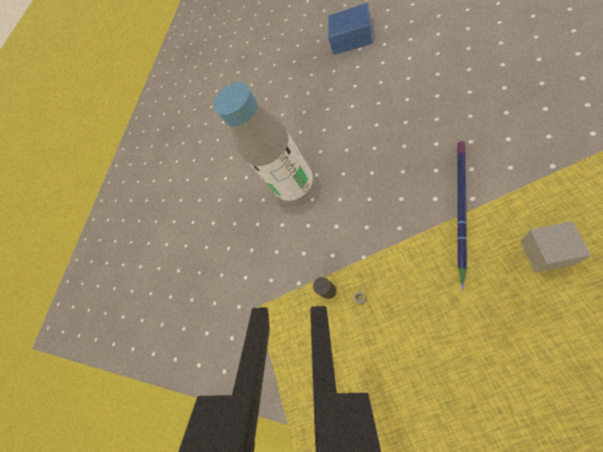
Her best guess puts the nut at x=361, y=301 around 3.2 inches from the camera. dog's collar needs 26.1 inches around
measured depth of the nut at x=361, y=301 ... 10.6 inches.
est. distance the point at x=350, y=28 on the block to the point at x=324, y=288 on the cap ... 12.4 inches.
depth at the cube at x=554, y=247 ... 8.5 inches.
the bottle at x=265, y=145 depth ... 9.7 inches.
